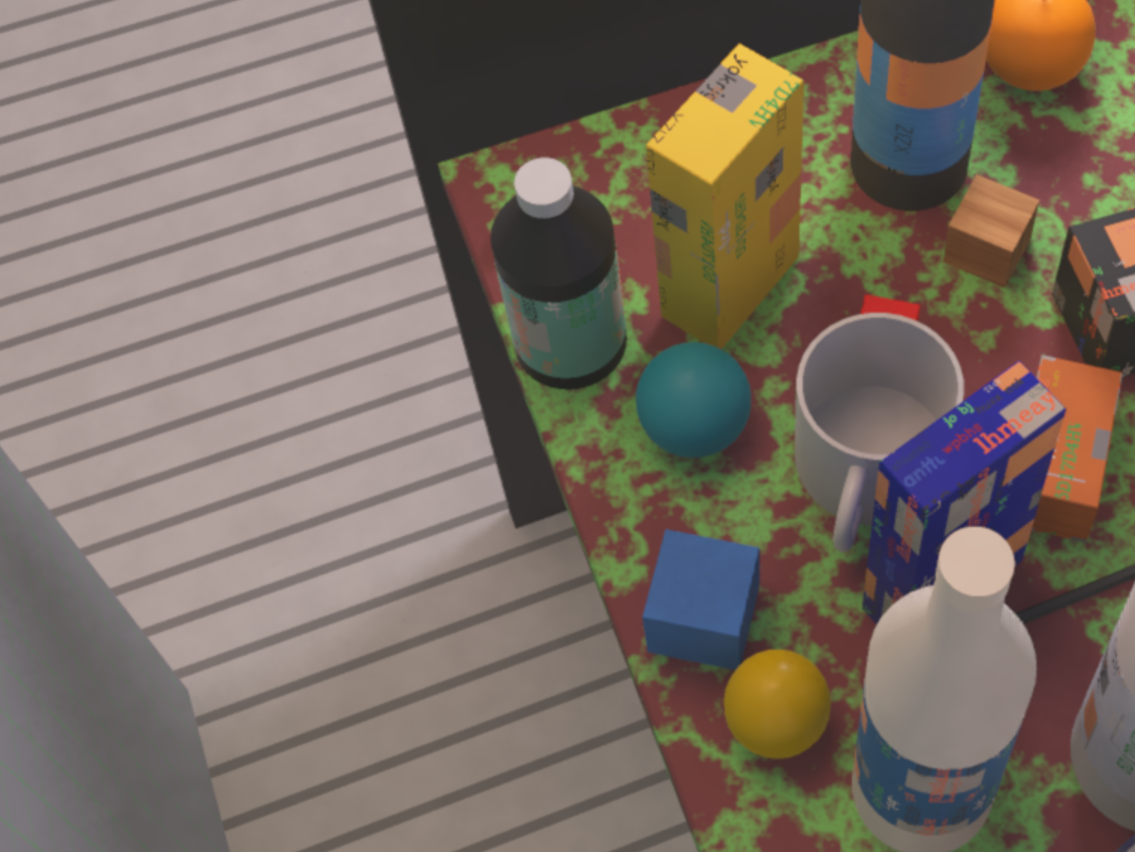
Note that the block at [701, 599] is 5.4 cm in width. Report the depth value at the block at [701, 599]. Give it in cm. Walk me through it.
True size: about 5.4 cm (your figure)
Opposite edges: (649, 588), (752, 610)
Apparent size = sqrt((752 - 649)^2 + (610 - 588)^2) = 105 px
Focal length: about 1900 px
Distance = focal length * true size / apparent size = 1900 * 5.4 / 105 = 97.7 cm
